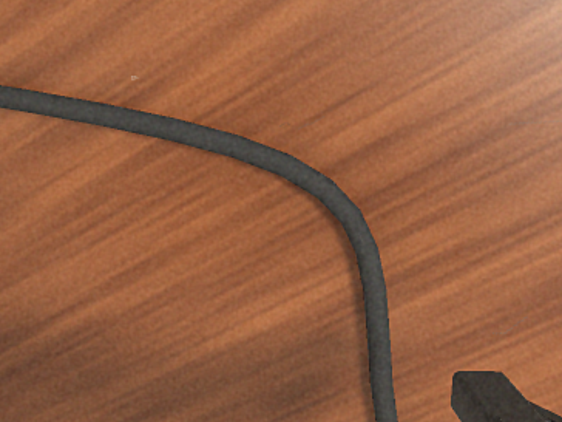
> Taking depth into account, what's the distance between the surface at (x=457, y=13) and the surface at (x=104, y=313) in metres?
Approximately 0.1 m.
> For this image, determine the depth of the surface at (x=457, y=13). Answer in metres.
That's 0.13 m.
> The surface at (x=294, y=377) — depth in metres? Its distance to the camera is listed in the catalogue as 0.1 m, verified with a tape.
It's 0.1 m away.
